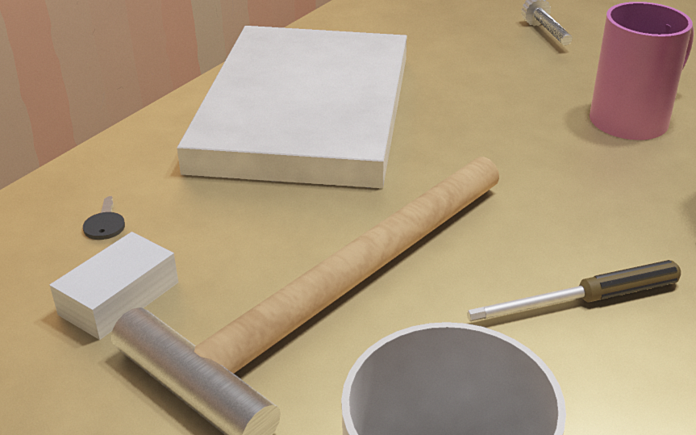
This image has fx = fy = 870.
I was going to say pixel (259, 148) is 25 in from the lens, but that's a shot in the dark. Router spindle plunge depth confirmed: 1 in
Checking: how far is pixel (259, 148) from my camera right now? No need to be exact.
26 in
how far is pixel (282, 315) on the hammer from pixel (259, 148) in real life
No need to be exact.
7 in
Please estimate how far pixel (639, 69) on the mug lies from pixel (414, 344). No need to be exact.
15 in
